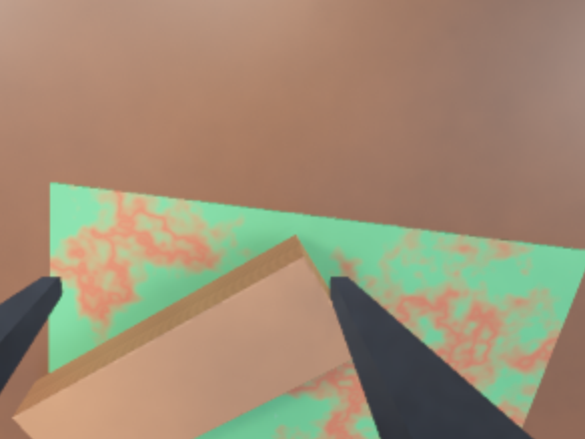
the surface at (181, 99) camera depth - 0.218 m
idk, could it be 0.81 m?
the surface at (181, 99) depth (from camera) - 0.218 m
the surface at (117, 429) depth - 0.233 m
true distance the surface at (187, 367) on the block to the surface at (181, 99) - 0.132 m
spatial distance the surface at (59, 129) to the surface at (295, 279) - 0.137 m
